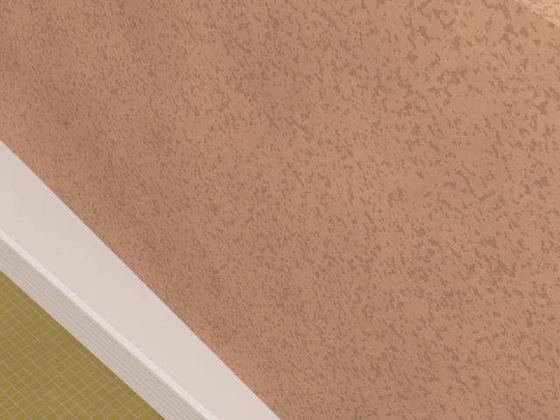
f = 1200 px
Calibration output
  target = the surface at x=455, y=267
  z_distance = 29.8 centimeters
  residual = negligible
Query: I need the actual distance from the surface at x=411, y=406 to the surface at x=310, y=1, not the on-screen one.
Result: 12.5 centimeters
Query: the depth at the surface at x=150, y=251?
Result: 46.1 centimeters
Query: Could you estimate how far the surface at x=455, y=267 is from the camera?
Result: 29.8 centimeters
